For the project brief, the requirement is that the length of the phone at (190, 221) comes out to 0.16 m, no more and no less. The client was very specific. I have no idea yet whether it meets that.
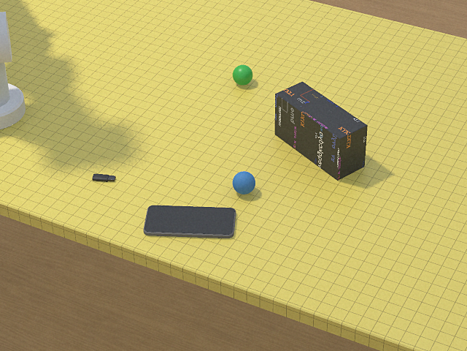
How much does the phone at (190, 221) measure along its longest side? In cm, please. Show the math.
Depth ≈ 192.8 cm
Edges: (145, 220), (234, 223)
Apparent size = √((234 − 145)² + (223 − 220)²) = 89 px
Focal length ≈ 1160 px
Physical size = depth × apparent size / focal length = 192.8 × 89 / 1160 = 14.8 cm
